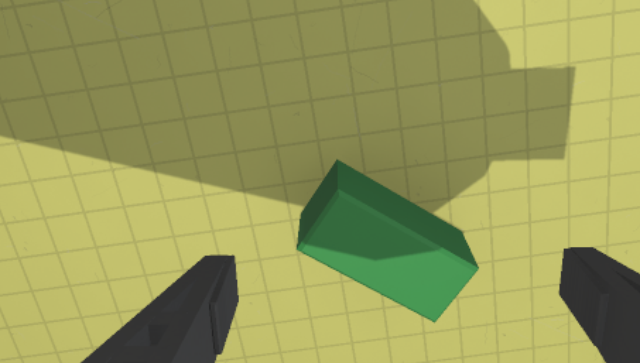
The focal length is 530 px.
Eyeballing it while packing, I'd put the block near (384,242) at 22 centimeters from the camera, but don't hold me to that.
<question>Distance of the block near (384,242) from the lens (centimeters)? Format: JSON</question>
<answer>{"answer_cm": 17.9}</answer>
